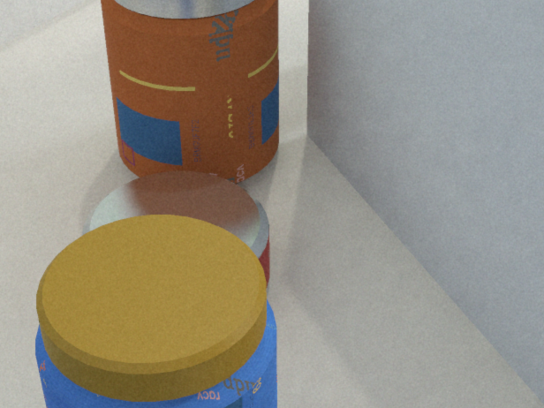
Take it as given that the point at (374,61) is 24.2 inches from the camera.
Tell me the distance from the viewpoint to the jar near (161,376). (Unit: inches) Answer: 13.7 inches from the camera.
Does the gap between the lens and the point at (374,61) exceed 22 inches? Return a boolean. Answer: true
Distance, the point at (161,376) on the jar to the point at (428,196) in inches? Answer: I get 11.2 inches.
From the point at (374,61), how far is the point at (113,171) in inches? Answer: It comes to 7.6 inches.
